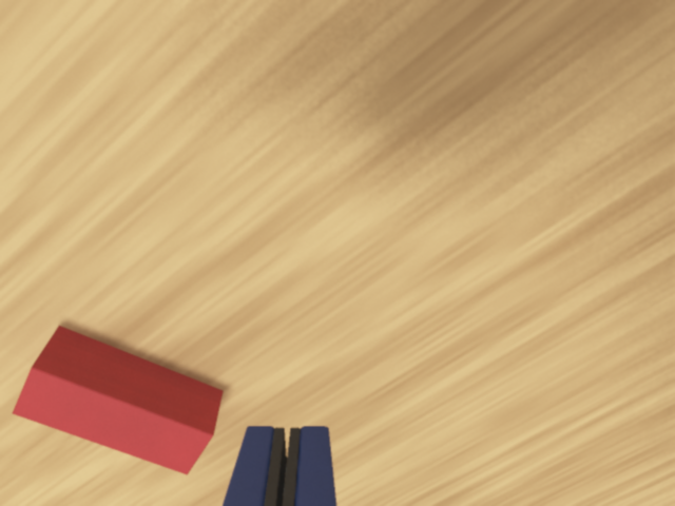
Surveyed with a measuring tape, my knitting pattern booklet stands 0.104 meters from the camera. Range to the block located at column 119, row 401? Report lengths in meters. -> 0.228 meters
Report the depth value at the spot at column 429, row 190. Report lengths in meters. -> 0.216 meters
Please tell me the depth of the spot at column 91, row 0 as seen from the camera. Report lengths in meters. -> 0.181 meters
